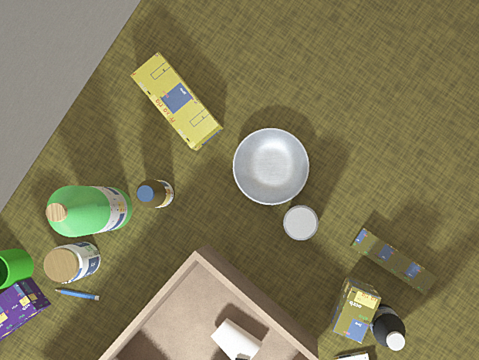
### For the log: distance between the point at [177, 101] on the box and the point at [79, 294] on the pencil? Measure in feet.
Roughly 1.5 feet.

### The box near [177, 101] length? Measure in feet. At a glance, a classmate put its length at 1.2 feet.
Roughly 0.6 feet.

